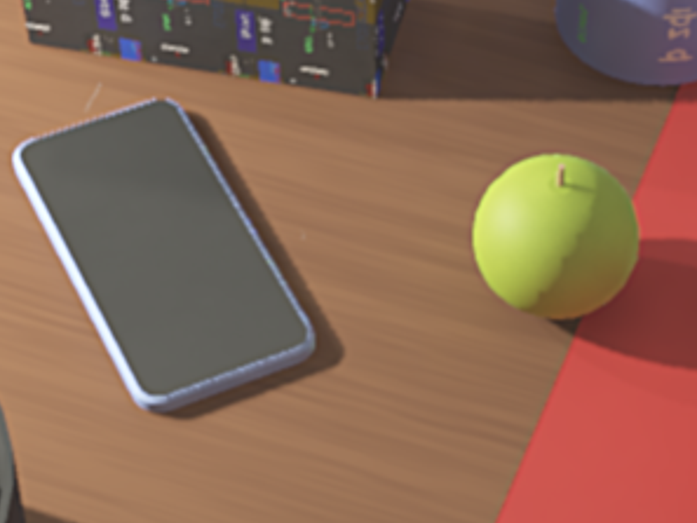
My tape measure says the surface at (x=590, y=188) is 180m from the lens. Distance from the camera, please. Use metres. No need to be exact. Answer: 180m can't be right. It looks like about 0.89m.
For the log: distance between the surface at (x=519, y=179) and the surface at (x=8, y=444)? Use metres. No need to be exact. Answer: 0.24m
